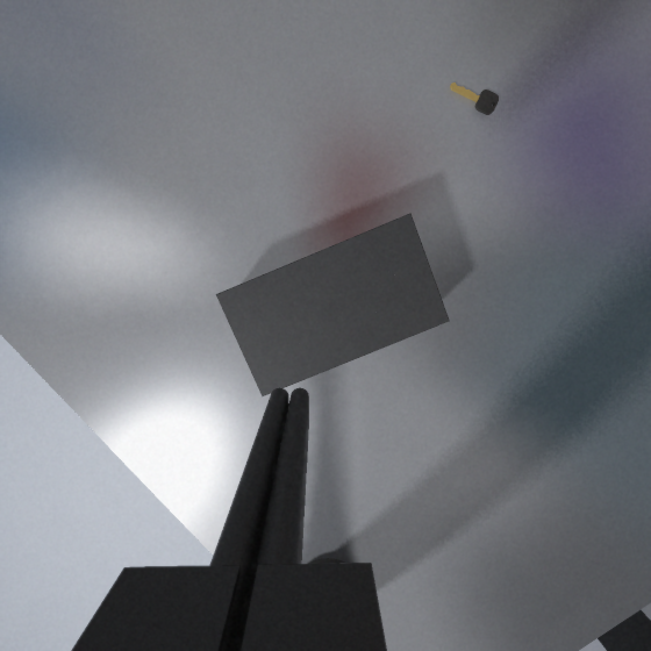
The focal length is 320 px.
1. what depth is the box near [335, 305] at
About 11.1 inches.
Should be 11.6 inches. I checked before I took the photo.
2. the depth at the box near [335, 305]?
11.6 inches.
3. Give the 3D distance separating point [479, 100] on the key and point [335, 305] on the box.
About 10.4 inches.
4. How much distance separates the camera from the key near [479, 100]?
About 13 inches.
